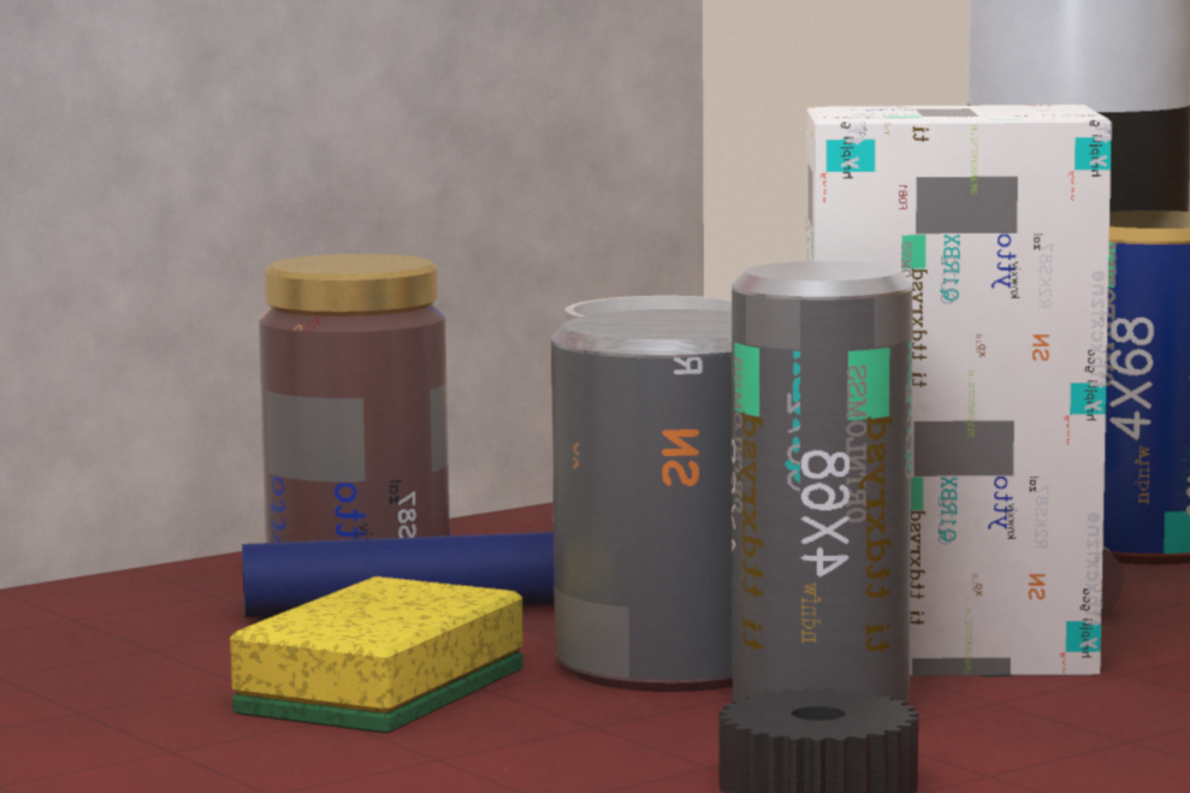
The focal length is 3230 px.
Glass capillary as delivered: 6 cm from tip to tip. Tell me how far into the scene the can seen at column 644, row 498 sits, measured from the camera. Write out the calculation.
Real span ≈ 12.0 cm
Edge pixels: (641, 311), (642, 690)
Span in the image = √((642 - 641)² + (690 - 311)²) = 379 px
Depth = focal length × real span / span in the image = 3230 × 12.0 / 379 = 102.3 cm
